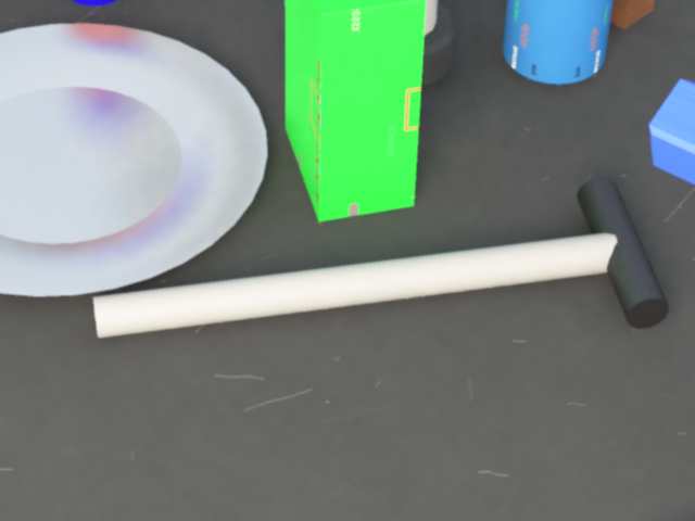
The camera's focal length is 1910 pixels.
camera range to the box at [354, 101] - 46 in.
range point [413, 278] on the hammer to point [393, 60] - 5 in.
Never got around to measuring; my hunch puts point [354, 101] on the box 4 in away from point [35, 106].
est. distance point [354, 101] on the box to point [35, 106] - 10 in.
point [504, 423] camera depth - 44 in.
